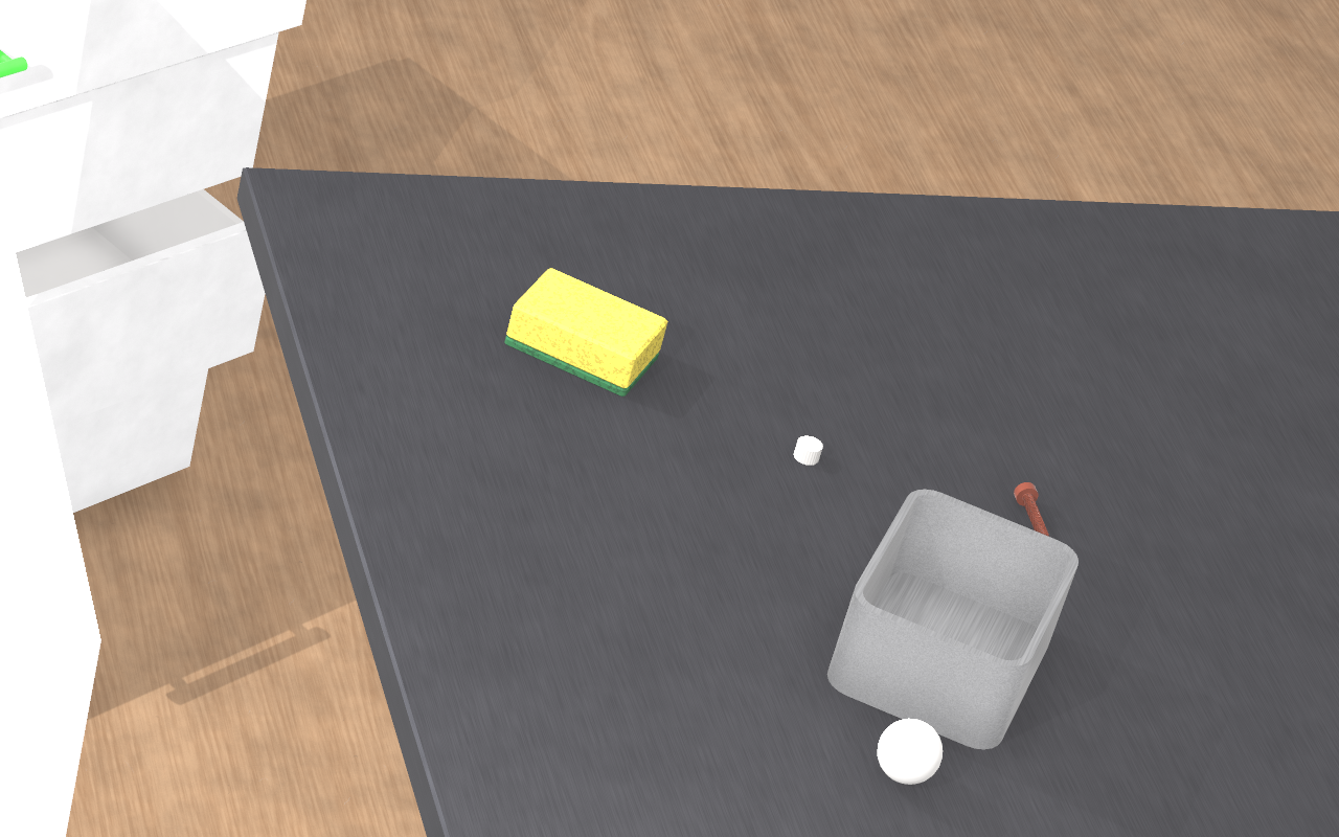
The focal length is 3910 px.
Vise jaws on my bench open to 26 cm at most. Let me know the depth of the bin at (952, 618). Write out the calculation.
Real size ≈ 12.2 cm
Edge pixels: (859, 579), (1042, 655)
Size in the image = √((1042 − 859)² + (655 − 579)²) = 198 px
Depth = focal length × real size / size in the image = 3910 × 12.2 / 198 = 240.9 cm
